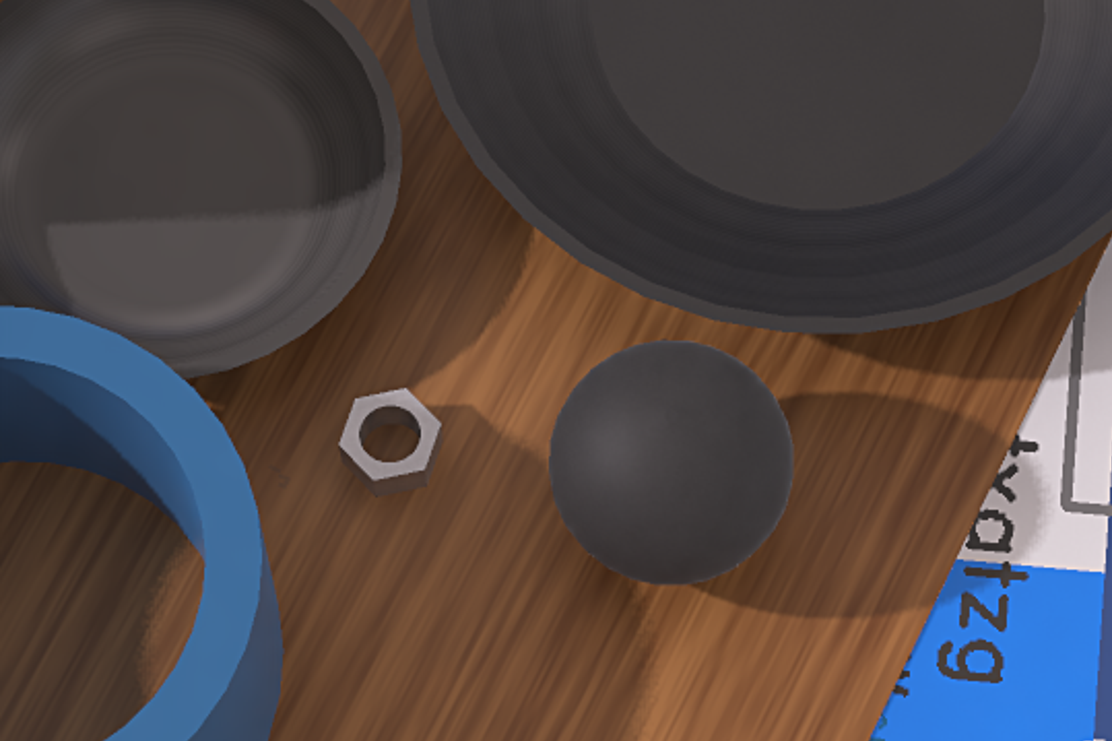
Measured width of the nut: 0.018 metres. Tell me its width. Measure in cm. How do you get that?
Physical size ≈ 1.8 cm (your figure)
There's nothing to calculate: the width is 1.8 cm.
